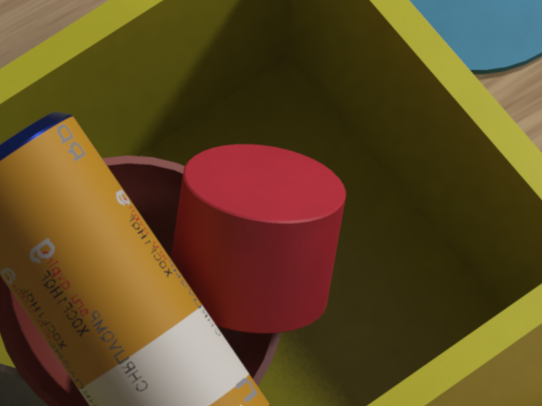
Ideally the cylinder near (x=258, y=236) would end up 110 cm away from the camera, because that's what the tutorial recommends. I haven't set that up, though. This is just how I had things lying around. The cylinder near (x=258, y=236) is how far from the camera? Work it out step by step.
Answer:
True span ≈ 5.8 cm
Edge pixels: (176, 227), (336, 250)
Apparent span = √((336 - 176)² + (250 - 227)²) = 162 px
Focal length ≈ 2750 px
Depth = focal length · true span / apparent span = 2750 · 5.8 / 162 = 98.5 cm
